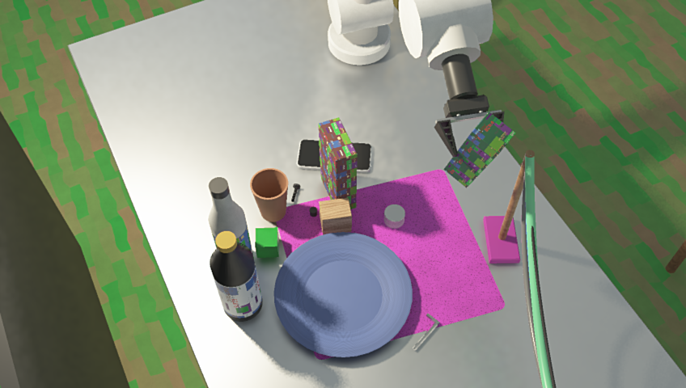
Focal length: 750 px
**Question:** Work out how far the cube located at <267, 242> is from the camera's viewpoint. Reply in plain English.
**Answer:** In camera coordinates, the cube located at <267, 242> has a depth of 51 in.

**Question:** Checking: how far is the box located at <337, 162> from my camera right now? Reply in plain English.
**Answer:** The box located at <337, 162> is at a depth of 48.9 in.

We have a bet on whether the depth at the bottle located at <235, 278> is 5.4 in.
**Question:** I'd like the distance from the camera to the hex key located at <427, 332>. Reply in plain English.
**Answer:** The camera is separated from the hex key located at <427, 332> by 48.6 in.

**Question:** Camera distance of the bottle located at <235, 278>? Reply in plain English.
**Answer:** In camera coordinates, the bottle located at <235, 278> has a depth of 44.5 in.

